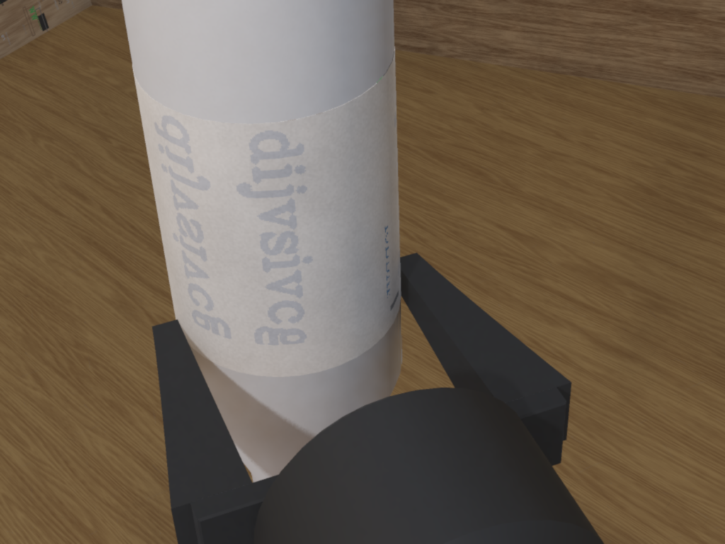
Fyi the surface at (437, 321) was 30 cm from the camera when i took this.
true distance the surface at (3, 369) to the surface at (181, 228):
178.4 cm
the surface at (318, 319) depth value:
28.6 cm
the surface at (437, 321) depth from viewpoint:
30 cm
